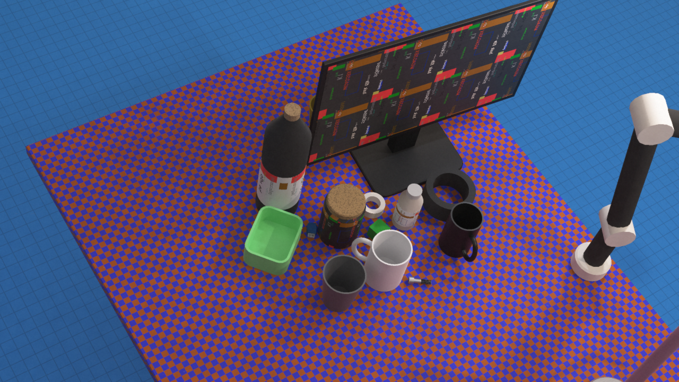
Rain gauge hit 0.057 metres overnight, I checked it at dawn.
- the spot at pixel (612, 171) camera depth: 3.16 metres
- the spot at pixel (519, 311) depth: 2.02 metres
